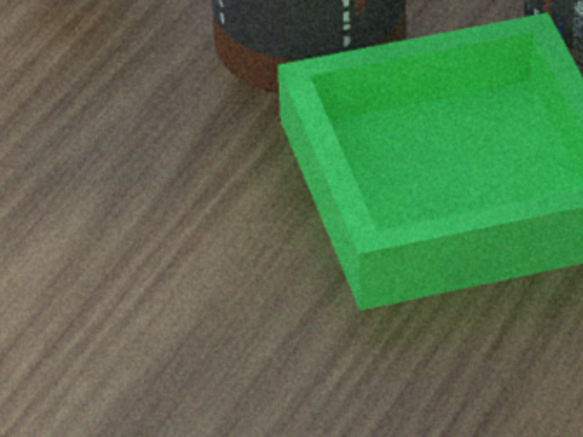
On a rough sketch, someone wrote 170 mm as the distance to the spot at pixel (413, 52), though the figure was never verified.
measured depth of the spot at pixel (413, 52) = 1021 mm
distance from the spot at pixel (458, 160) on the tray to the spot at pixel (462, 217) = 53 mm
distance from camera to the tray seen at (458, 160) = 1012 mm
